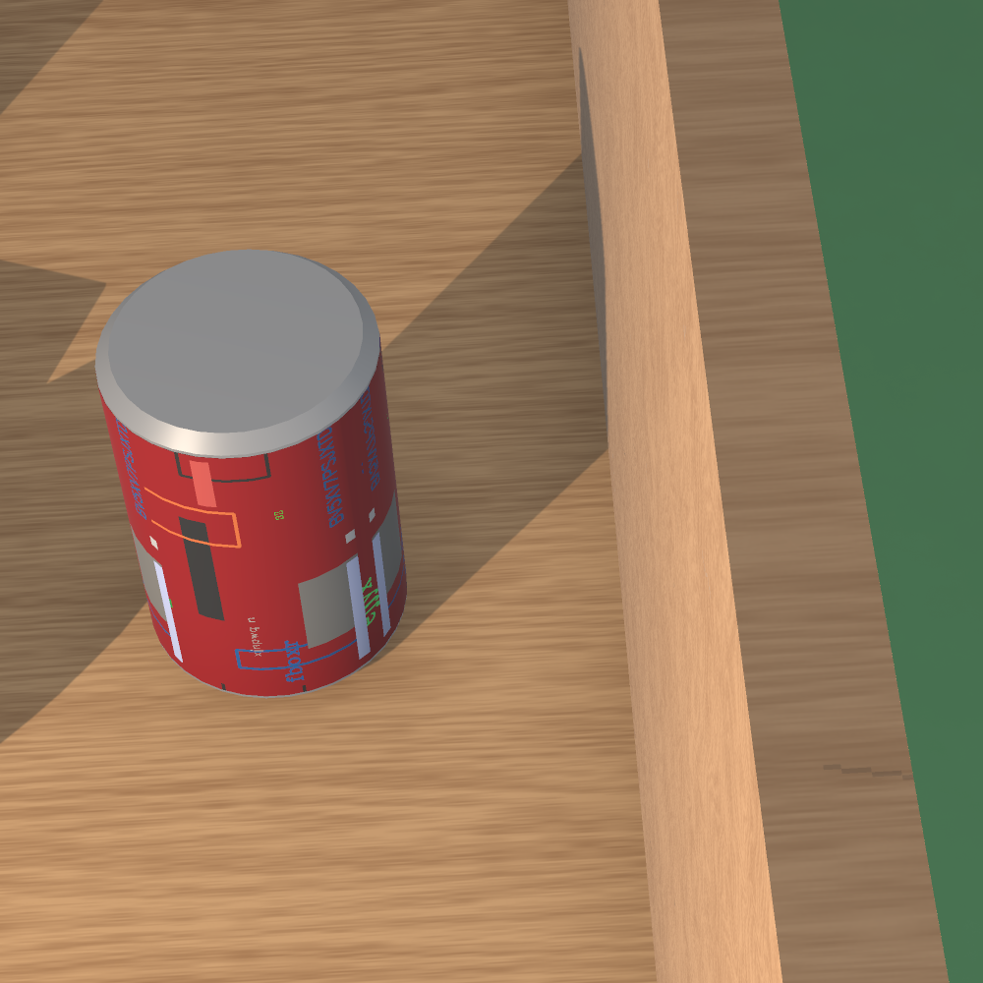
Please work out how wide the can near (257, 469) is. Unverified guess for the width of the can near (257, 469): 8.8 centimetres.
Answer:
7.3 centimetres.
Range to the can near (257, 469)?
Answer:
66.6 centimetres.
